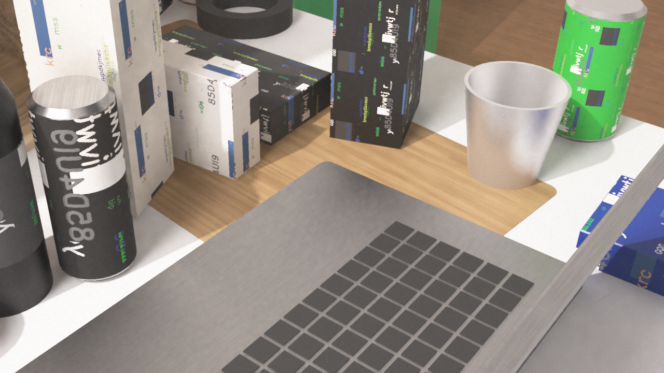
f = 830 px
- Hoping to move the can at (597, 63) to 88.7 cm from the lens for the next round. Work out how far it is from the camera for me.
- ~68.9 cm
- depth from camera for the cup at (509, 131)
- ~62.9 cm
